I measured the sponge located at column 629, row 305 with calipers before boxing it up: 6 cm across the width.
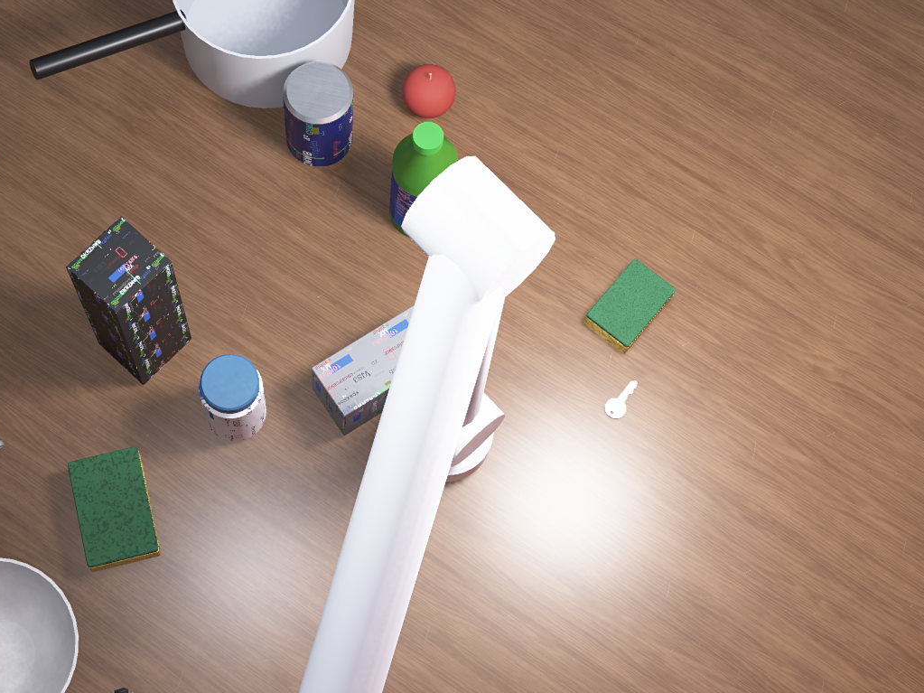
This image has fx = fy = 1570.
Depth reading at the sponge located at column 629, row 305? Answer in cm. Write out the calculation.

Real size = 6.0 cm (your figure)
Endpoints: (608, 288), (649, 323)
Apparent size = √((649 - 608)² + (323 - 288)²) = 54 px
Depth = focal length · real size / apparent size = 1570 · 6.0 / 54 = 174.4 cm
